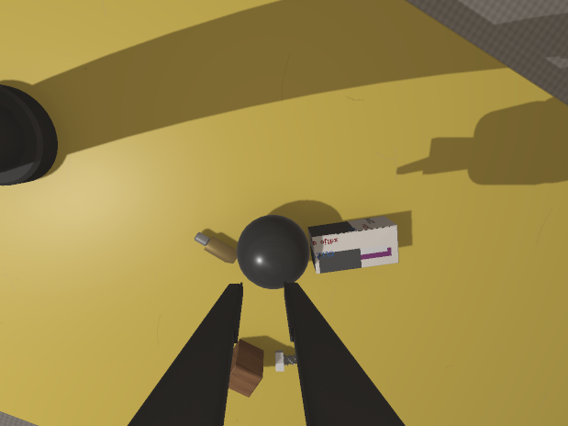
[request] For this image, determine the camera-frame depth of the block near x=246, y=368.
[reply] That's 10.9 inches.
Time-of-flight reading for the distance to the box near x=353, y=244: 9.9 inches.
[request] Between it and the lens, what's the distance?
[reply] The camera is 9.9 inches from the box near x=353, y=244.
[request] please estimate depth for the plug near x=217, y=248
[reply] 10.3 inches from the camera.
